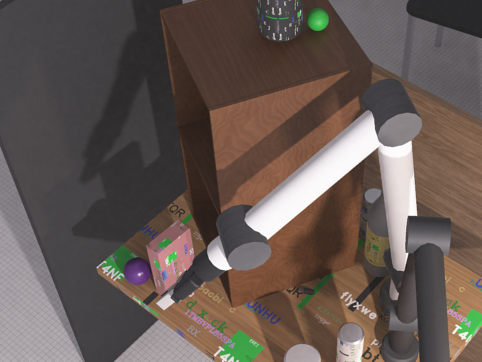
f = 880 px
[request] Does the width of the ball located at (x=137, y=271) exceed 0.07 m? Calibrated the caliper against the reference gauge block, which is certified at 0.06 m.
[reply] no
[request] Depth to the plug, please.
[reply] 1.96 m
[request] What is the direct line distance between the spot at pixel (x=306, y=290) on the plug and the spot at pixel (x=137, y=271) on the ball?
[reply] 0.38 m
